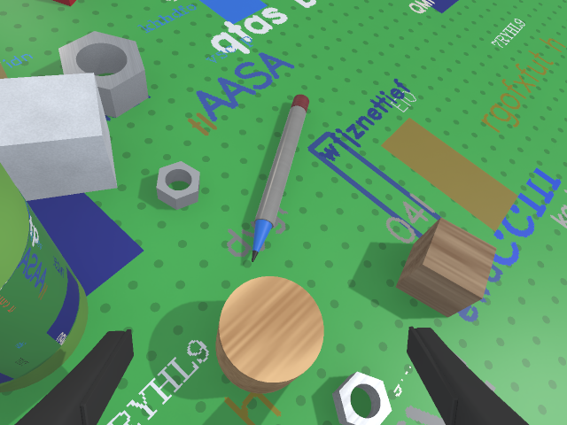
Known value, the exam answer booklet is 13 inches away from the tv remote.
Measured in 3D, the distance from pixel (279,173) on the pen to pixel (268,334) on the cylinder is 4 inches.
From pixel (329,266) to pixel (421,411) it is 3 inches.
